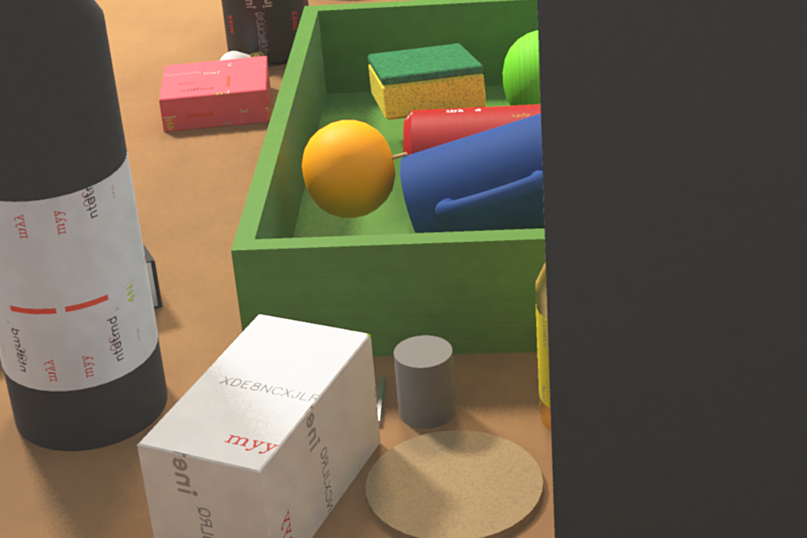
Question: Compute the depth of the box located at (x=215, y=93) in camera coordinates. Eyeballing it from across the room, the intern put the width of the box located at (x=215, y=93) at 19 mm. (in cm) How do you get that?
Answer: Real size ~ 8.8 cm
Edges: (158, 99), (270, 88)
Size in pixels = sqrt((270 - 158)**2 + (99 - 88)**2) = 113 px
Focal length ~ 1540 px
Depth = focal length * real size / size in pixels = 1540 * 8.8 / 113 = 119.9 cm
